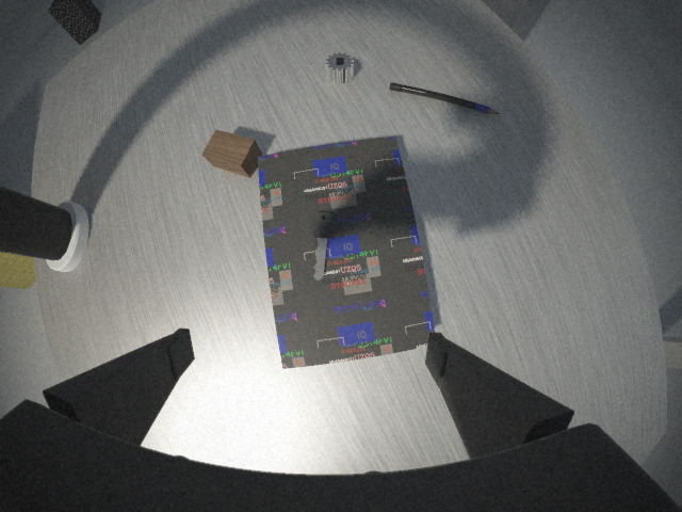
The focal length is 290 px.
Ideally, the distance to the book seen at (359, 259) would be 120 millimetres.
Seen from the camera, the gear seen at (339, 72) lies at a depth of 258 millimetres.
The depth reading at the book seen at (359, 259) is 230 millimetres.
